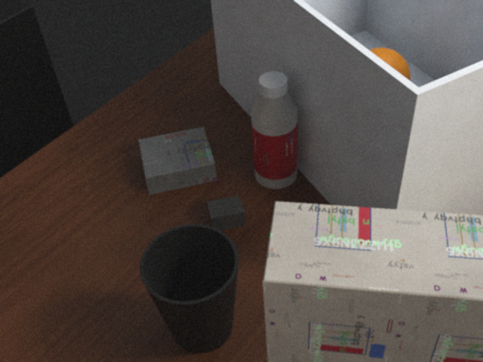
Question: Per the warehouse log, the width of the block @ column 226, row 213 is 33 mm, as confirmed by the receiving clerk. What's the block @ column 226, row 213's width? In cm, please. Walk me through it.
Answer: Physical size = 3.3 cm (given)
No estimate is needed, so the answer is 3.3 cm.
